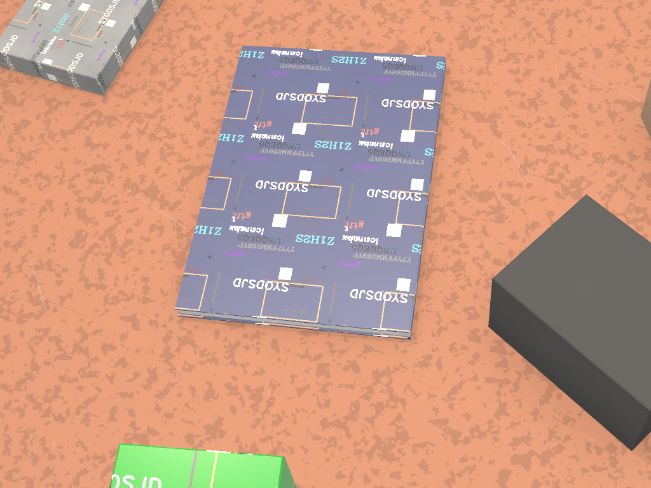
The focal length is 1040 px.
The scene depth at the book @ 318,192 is 0.722m.
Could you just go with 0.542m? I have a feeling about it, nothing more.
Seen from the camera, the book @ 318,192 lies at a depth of 0.722m.
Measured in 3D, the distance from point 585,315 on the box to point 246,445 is 0.221m.
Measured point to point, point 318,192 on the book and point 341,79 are 0.101m apart.
